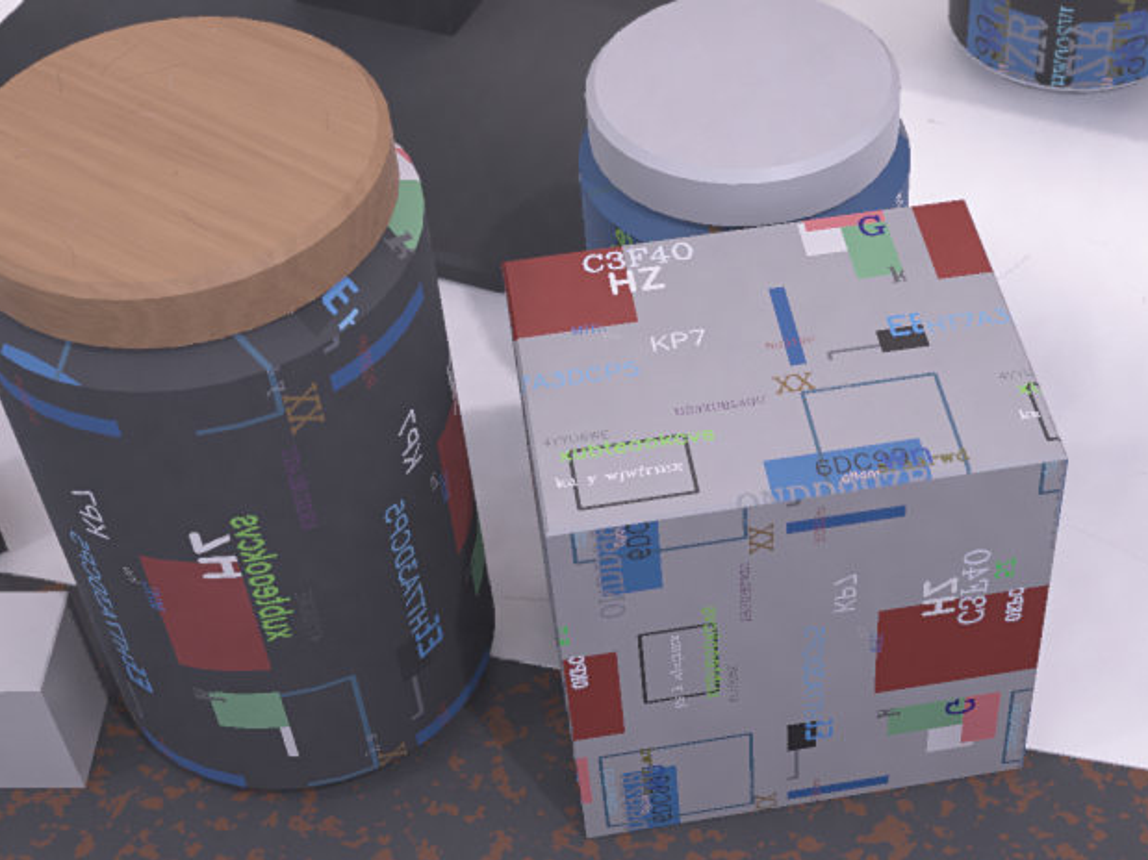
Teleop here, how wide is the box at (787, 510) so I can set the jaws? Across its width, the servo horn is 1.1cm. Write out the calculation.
Distance ≈ 36.8 cm
Edges: (542, 550), (1065, 476)
Size in the image = sqrt((1065 - 542)^2 + (550 - 476)^2) = 528 px
Focal length ≈ 2040 px
Actual size = distance * size in the image / focal length = 36.8 * 528 / 2040 = 9.5 cm
